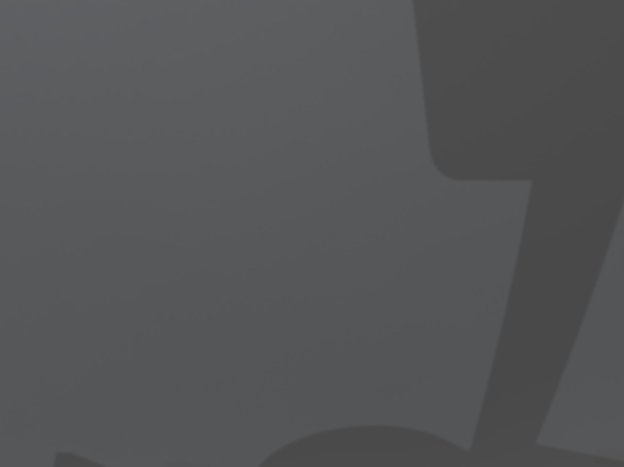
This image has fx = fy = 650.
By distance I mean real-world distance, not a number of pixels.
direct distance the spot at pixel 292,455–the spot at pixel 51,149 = 108mm
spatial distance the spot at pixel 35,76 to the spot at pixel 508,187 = 77mm
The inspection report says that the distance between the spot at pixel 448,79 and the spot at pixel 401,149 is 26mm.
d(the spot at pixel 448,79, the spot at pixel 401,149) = 26mm
